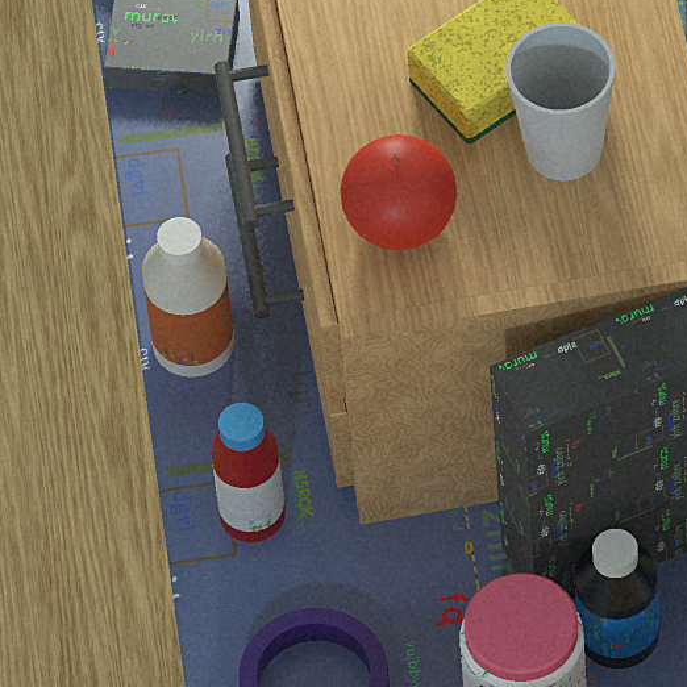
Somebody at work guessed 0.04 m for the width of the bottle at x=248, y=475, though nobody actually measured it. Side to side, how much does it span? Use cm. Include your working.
Depth: about 493.7 cm
Endpoints: (215, 476), (279, 468)
Span in pixels = sqrt((279 - 215)^2 + (476 - 468)^2) = 64 px
Focal length: about 7380 px
Physical span = depth * span in pixels / focal length = 493.7 * 64 / 7380 = 4.3 cm
